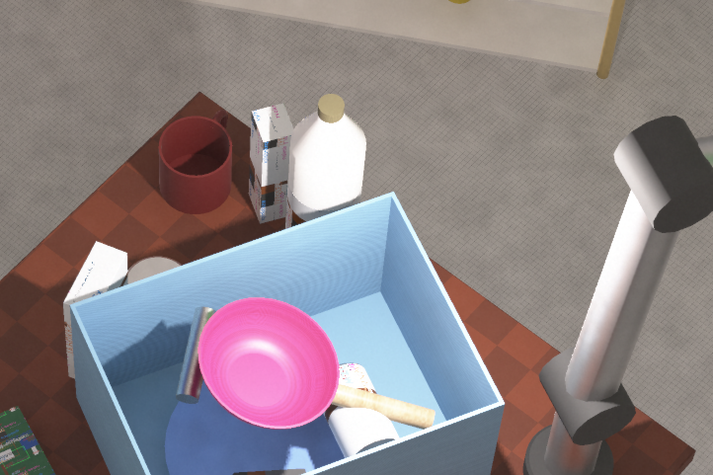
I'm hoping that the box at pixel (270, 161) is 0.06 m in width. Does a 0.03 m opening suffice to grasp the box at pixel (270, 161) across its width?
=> Nope.
